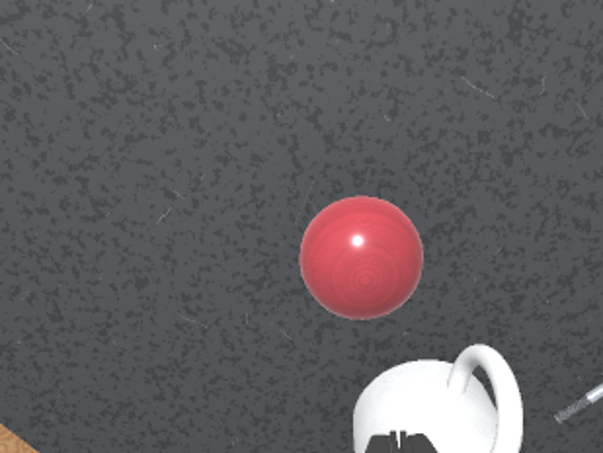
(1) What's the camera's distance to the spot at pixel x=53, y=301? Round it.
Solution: 27 cm
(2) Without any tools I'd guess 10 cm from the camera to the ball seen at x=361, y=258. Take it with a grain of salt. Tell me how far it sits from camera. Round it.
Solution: 20 cm
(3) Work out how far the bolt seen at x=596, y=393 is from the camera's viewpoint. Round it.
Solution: 26 cm
